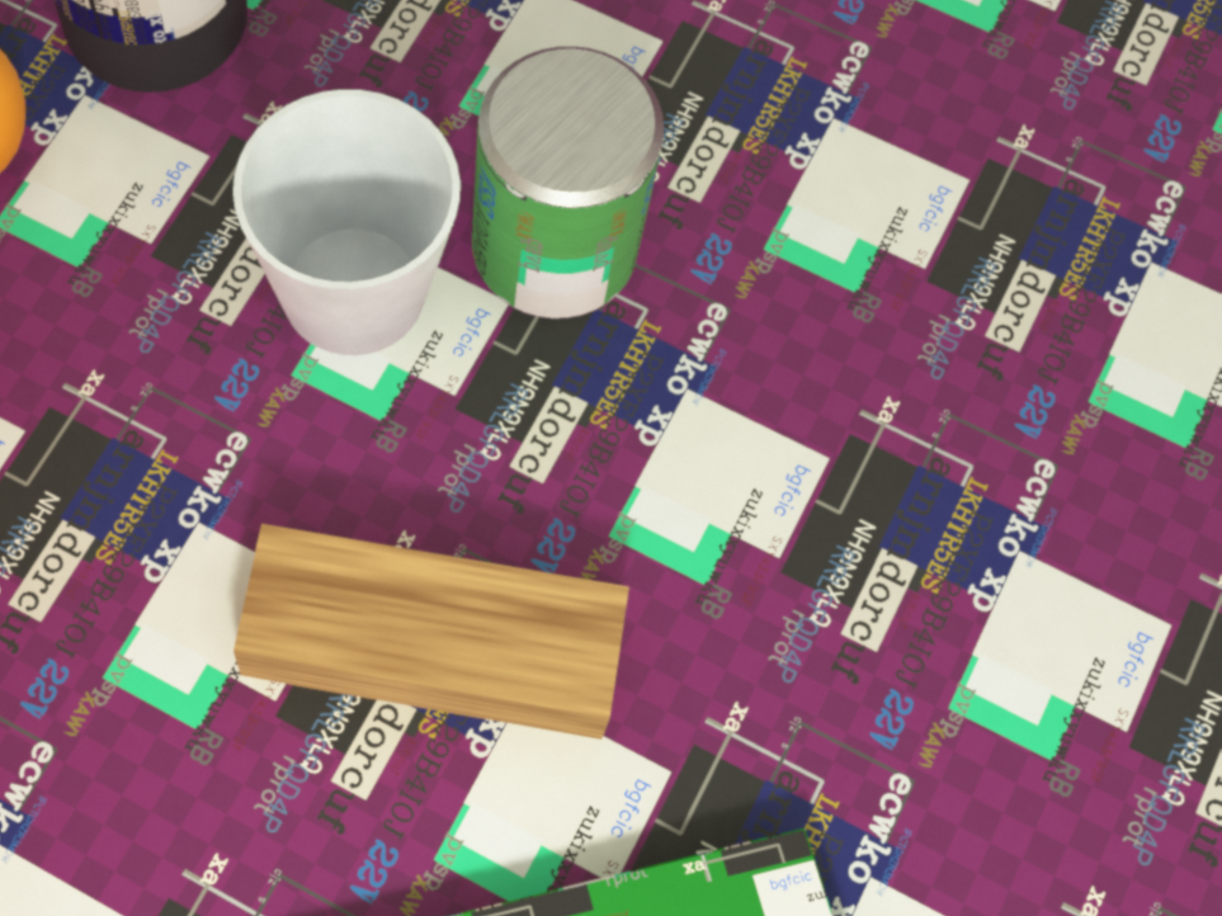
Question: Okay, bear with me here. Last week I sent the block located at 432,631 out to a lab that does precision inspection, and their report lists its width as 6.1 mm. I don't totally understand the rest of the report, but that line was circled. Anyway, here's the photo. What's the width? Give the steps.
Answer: 6.1 mm can't be right, so I'll go by the picture.
Distance from the camera ≈ 79.6 cm
Edges: (417, 706), (443, 556)
Size in pixels = √((443 − 417)² + (706 − 556)²) = 152 px
Focal length ≈ 1990 px
Physical size = distance from the camera × size in pixels ÷ focal length = 79.6 × 152 ÷ 1990 = 6.1 cm
